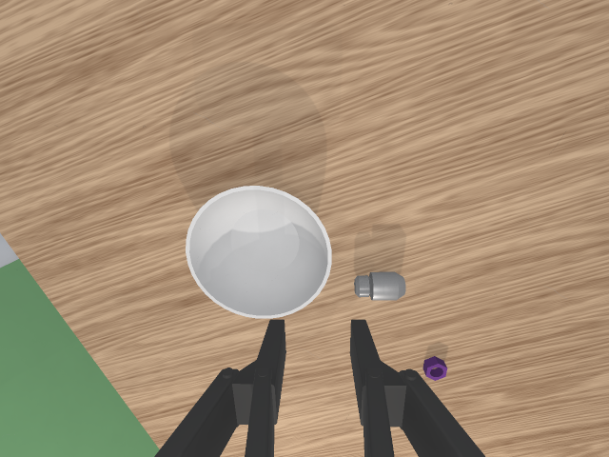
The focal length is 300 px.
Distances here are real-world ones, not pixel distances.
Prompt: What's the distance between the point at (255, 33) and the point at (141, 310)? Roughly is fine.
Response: Roughly 0.27 m.

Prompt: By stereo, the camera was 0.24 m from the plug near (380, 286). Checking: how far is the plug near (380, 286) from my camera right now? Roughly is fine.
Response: It's 0.24 m.

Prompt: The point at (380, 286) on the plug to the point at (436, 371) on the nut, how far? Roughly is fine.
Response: 0.12 m

